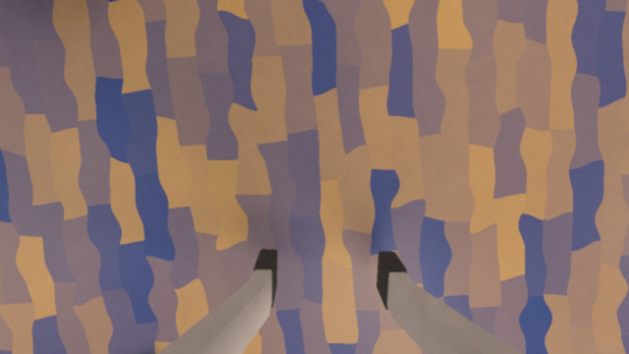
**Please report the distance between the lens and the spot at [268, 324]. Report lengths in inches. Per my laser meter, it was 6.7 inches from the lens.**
6.7 inches

